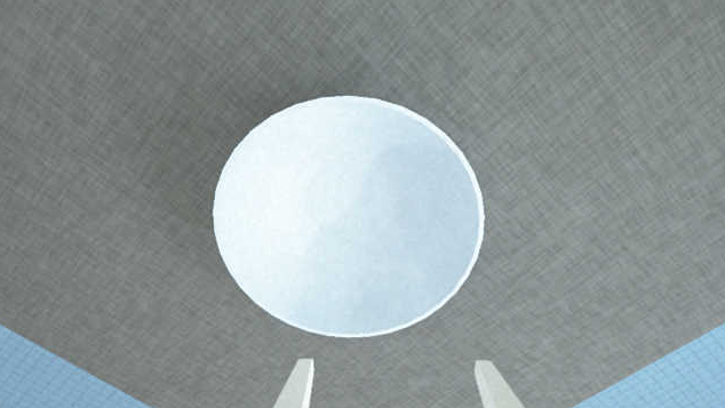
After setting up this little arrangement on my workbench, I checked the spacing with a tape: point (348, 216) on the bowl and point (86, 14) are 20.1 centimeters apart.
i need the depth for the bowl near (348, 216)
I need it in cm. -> 25.7 centimeters
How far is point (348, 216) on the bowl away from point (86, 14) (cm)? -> 20.1 centimeters
